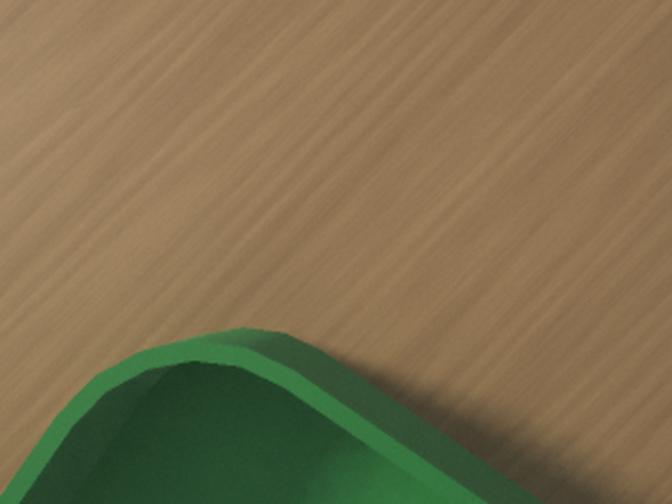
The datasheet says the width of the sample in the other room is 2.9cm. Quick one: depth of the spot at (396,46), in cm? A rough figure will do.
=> 15
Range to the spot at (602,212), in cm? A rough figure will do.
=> 14
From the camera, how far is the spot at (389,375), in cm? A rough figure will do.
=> 15
